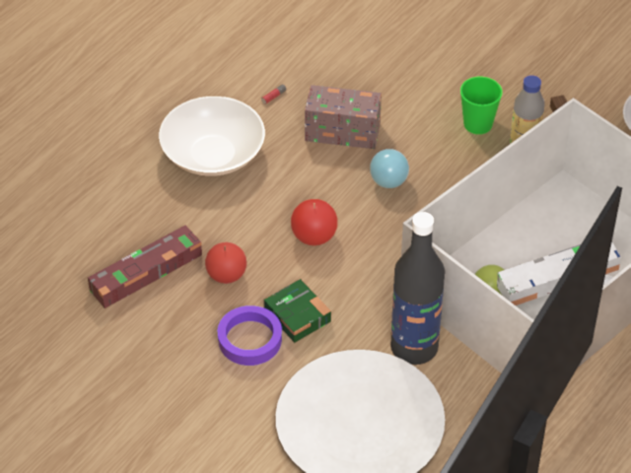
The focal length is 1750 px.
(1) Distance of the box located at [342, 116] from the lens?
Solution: ~301 centimetres
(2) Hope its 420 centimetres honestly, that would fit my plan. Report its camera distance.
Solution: ~301 centimetres
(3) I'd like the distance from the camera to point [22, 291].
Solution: ~285 centimetres
